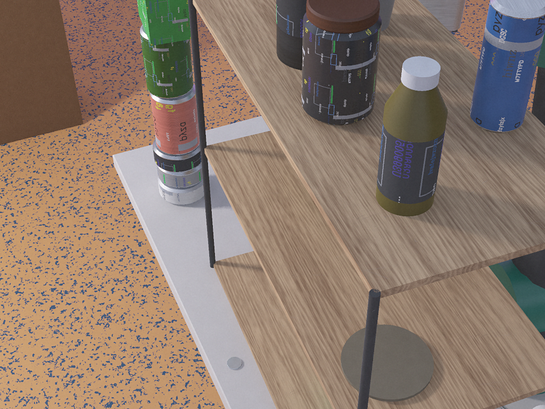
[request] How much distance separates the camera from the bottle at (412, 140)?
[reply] approximately 27.5in
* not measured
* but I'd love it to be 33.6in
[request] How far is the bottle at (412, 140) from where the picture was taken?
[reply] approximately 27.5in
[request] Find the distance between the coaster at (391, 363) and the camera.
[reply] approximately 36.3in
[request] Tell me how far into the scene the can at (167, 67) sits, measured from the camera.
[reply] approximately 51.2in
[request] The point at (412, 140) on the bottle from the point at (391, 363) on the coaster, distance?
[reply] approximately 12.5in
